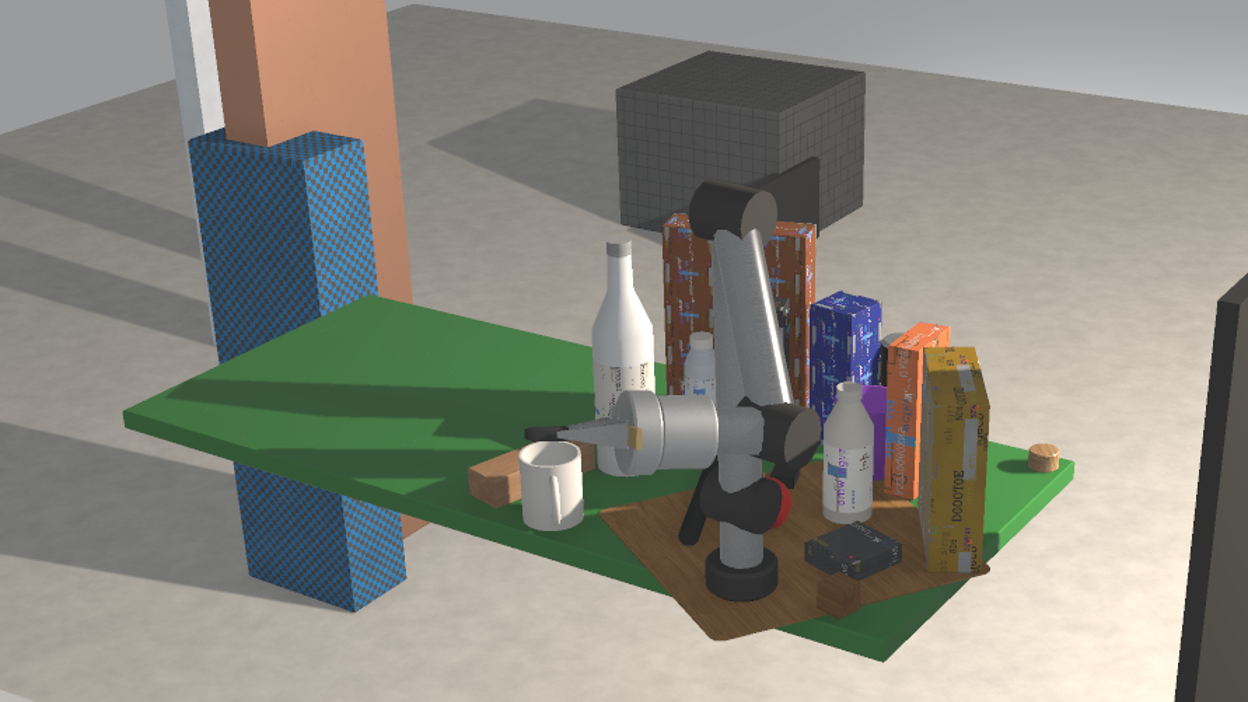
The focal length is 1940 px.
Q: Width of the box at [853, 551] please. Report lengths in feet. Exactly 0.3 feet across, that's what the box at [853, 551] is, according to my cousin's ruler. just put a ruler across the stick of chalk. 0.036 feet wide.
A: 0.3 feet
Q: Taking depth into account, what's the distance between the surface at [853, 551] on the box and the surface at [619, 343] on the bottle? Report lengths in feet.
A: about 1.3 feet
